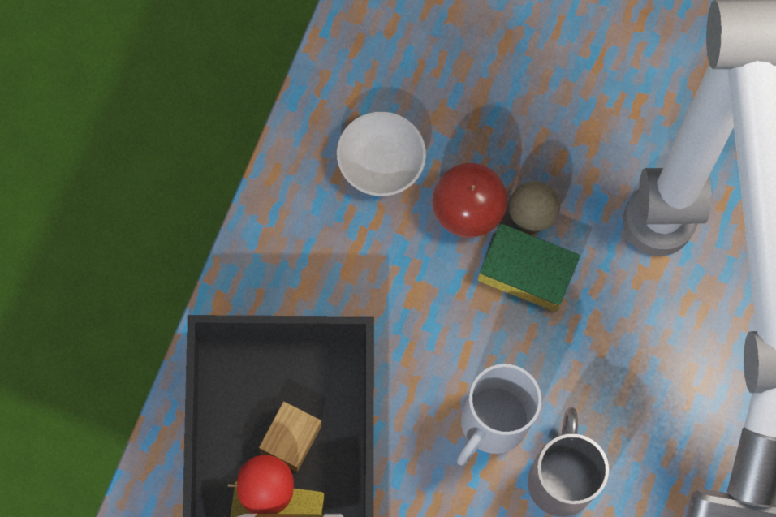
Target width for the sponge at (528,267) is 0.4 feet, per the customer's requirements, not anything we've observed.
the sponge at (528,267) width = 0.3 feet
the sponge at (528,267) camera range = 6.5 feet
